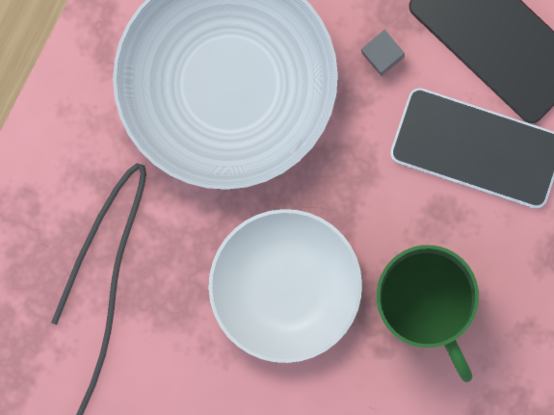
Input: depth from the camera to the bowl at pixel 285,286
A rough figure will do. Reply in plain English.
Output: Approximately 166 centimetres.
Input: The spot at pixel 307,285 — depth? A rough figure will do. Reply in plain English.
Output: 166 centimetres from the camera.
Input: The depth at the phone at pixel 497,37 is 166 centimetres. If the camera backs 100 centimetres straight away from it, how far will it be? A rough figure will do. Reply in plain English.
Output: That comes to 266 centimetres.
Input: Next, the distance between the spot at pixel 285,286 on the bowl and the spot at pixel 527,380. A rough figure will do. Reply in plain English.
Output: It comes to 22 centimetres.
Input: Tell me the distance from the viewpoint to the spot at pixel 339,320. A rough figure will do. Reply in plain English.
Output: 164 centimetres from the camera.
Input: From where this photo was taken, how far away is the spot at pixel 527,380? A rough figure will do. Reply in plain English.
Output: 165 centimetres.
